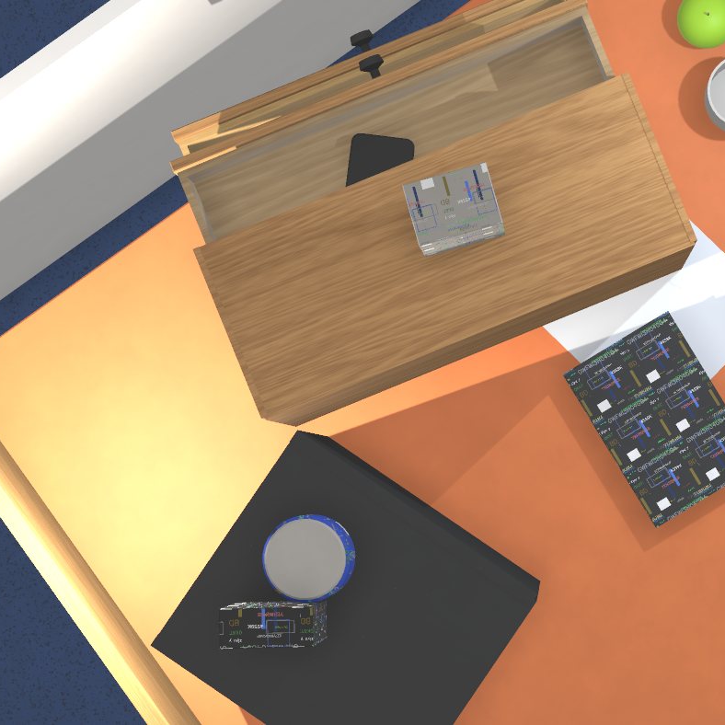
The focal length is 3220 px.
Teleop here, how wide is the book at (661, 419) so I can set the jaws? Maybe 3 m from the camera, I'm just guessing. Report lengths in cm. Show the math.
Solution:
Depth ≈ 378.8 cm
Endpoints: (609, 451), (714, 387)
Size in the image = √((714 - 609)² + (451 - 387)²) = 123 px
Physical size = depth · size in the image / focal length = 378.8 · 123 / 3220 = 14.5 cm
